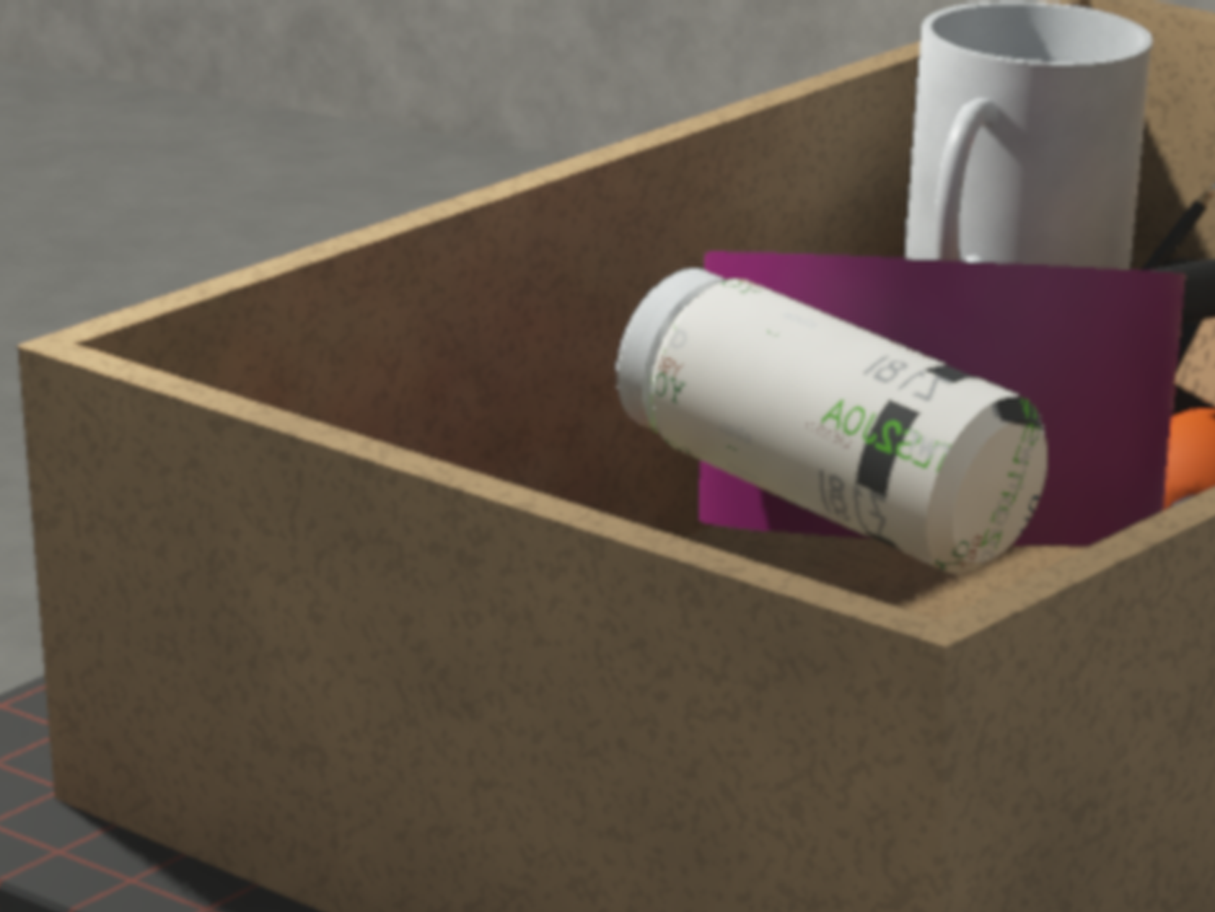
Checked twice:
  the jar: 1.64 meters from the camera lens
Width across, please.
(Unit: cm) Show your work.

Depth ~ 164.0 cm (from the question)
Edges: (796, 501), (867, 334)
Size in pixels = sqrt((867 - 796)**2 + (501 - 334)**2) = 181 px
Focal length ~ 4260 px
Physical size = depth * size in pixels / focal length = 164.0 * 181 / 4260 = 7.0 cm
